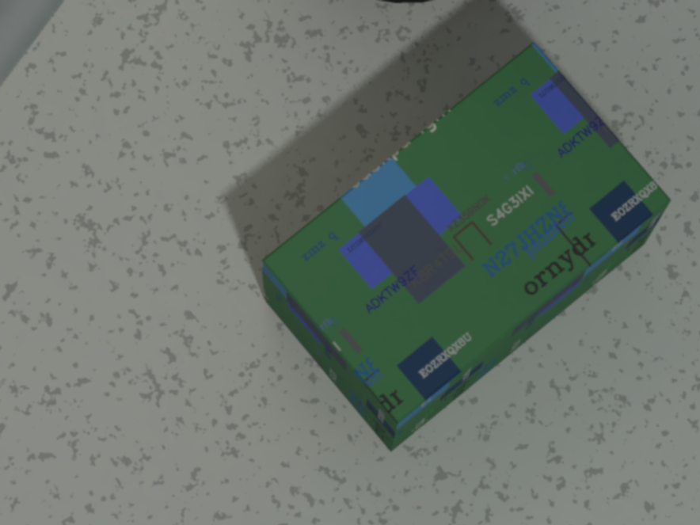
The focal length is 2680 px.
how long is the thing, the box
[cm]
I'd say 13 cm.
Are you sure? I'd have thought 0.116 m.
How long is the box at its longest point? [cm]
Roughly 13 cm.
